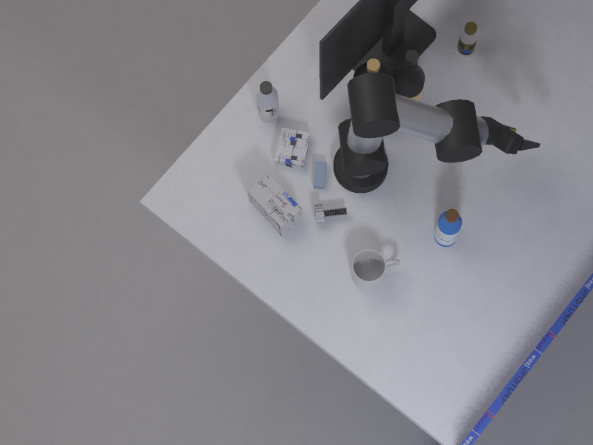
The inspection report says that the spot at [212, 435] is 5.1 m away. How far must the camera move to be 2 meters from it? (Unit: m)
3.1 meters
